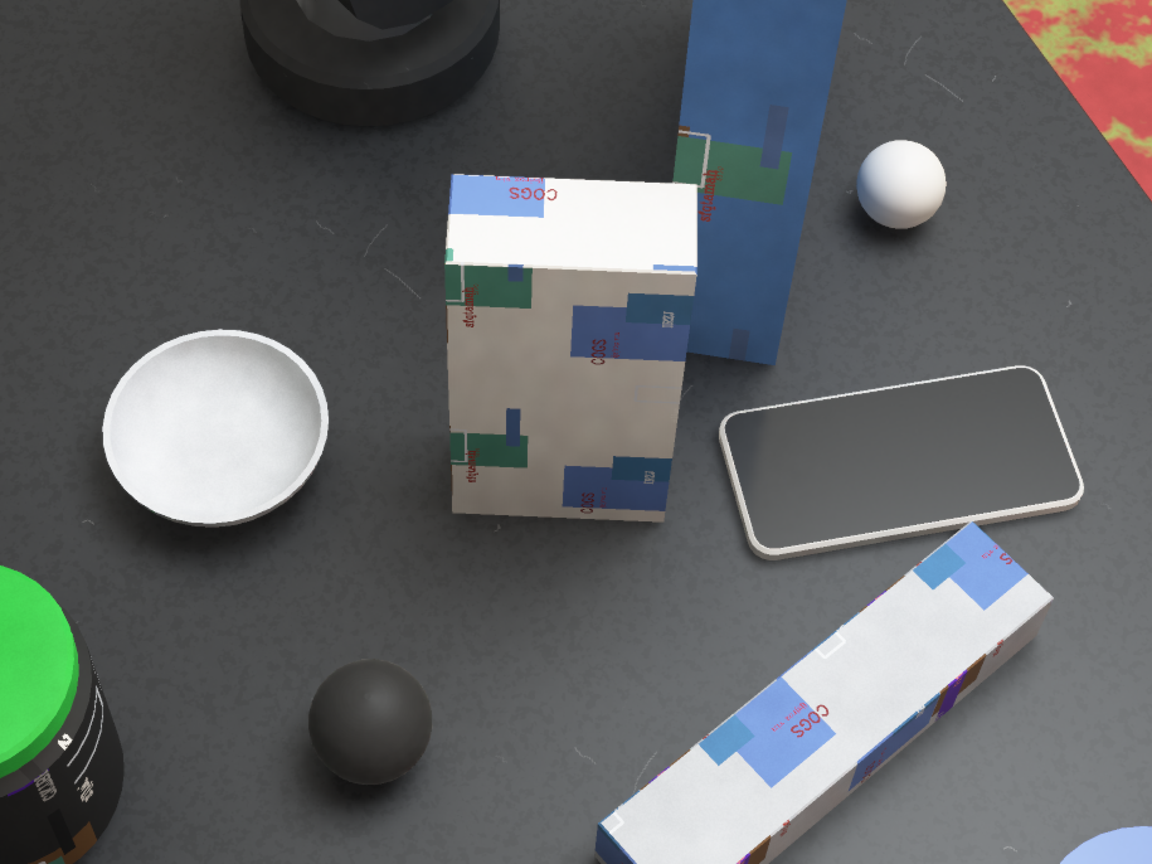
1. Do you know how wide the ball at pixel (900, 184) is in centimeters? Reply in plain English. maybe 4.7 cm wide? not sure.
Edge to edge, the ball at pixel (900, 184) spans 3.9 cm.
